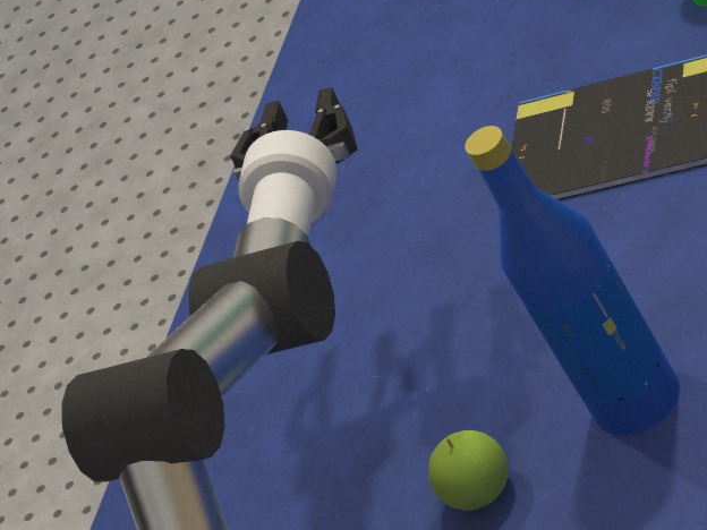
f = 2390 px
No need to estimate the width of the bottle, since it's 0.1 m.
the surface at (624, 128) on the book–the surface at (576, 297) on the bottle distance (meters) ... 0.54
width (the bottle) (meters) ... 0.1
